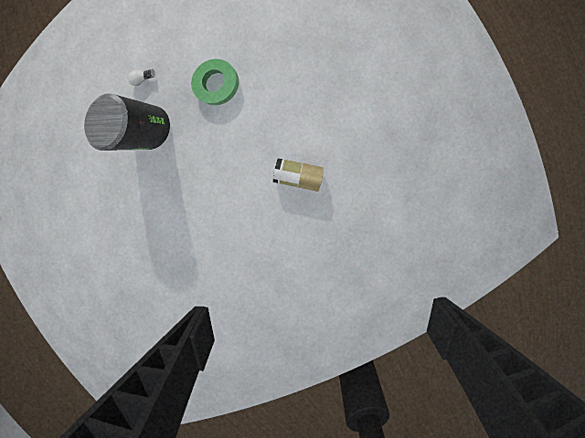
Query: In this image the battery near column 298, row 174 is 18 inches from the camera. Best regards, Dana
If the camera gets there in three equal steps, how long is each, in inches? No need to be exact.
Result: It works out to 6 inches.
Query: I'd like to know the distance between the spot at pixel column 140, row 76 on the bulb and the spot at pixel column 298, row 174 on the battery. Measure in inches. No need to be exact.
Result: It comes to 14 inches.
